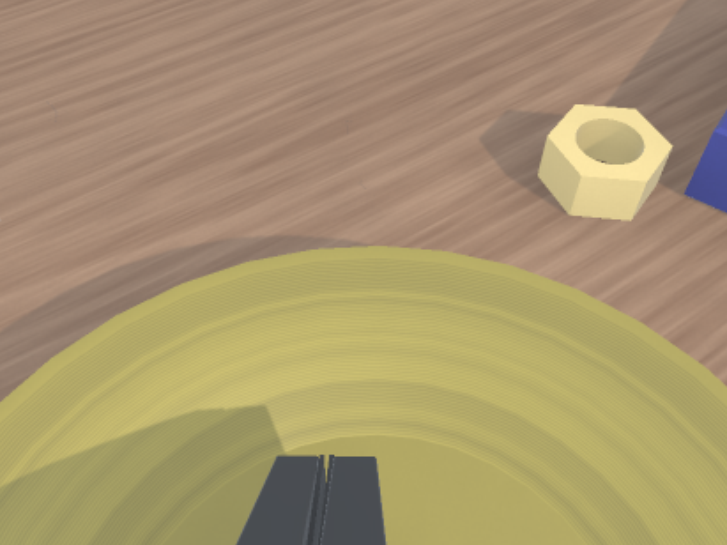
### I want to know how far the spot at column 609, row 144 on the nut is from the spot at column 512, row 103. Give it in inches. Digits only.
1.3

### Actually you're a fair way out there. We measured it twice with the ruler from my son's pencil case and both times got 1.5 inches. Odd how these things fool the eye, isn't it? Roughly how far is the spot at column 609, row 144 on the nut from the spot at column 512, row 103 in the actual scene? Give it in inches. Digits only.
1.5

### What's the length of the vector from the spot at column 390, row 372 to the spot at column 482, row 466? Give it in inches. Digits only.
1.1

